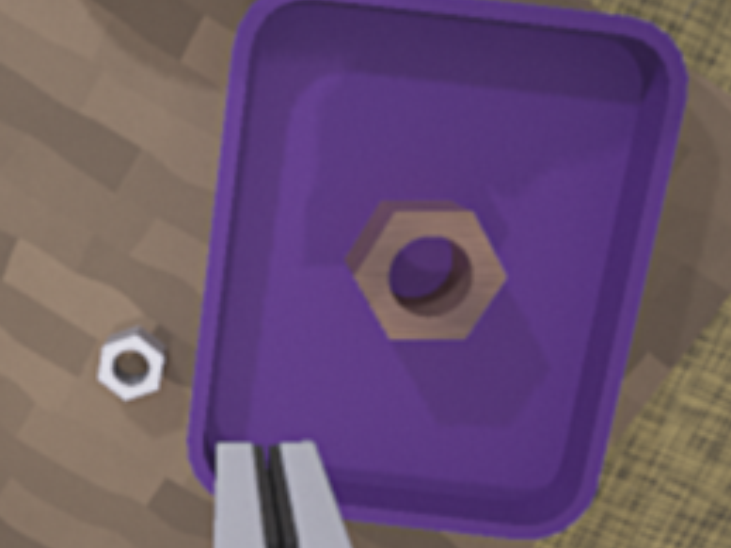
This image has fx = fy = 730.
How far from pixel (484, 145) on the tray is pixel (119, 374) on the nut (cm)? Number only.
13.8
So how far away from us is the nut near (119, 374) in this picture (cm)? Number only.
23.3
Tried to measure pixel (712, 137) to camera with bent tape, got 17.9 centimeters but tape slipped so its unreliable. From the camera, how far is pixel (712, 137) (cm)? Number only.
25.3
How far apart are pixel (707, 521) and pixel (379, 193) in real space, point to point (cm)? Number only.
16.5
